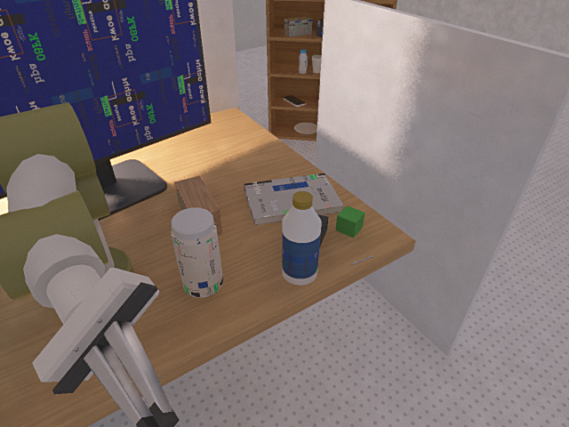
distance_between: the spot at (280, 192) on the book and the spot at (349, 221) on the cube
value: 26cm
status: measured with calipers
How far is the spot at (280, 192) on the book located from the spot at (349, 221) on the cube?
26cm
